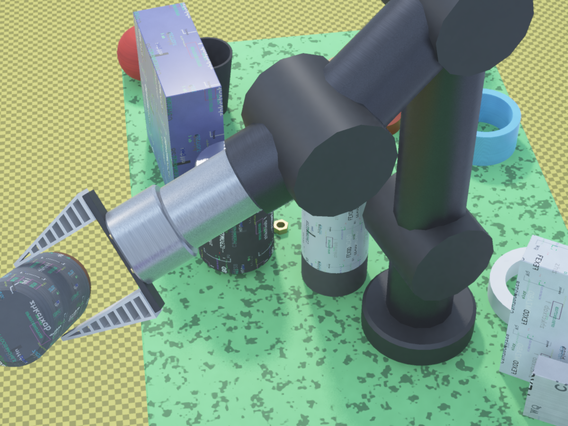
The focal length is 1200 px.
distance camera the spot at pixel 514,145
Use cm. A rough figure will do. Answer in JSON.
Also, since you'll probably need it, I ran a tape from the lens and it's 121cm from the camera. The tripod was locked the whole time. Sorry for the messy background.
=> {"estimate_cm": 121}
